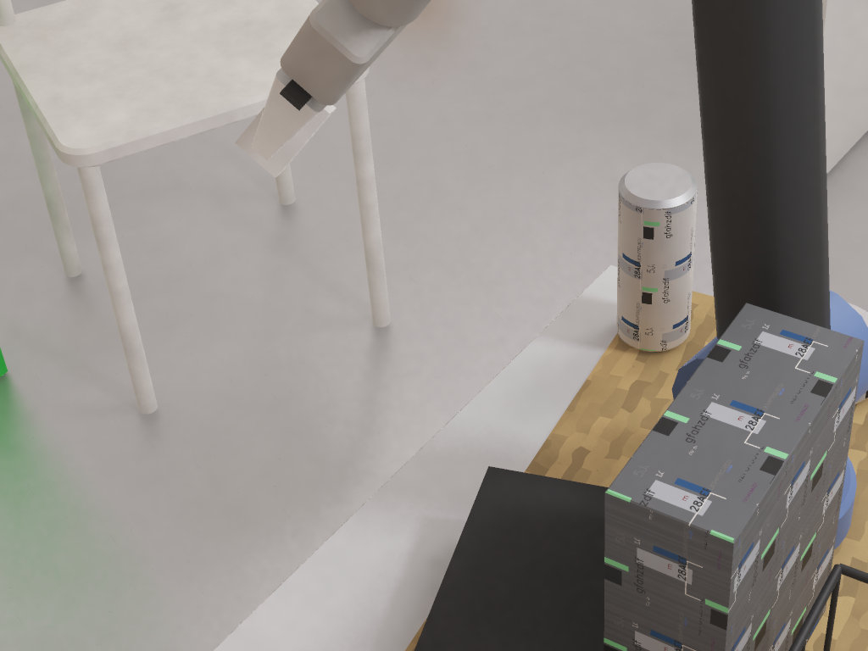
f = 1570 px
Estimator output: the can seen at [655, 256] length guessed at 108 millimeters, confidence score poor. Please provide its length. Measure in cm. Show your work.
Distance ≈ 109.6 cm
Edge pixels: (655, 352), (658, 163)
Size in pixels = √((658 - 655)² + (352 - 163)²) = 189 px
True size = distance × size in pixels / focal length = 109.6 × 189 / 1570 = 13.2 cm
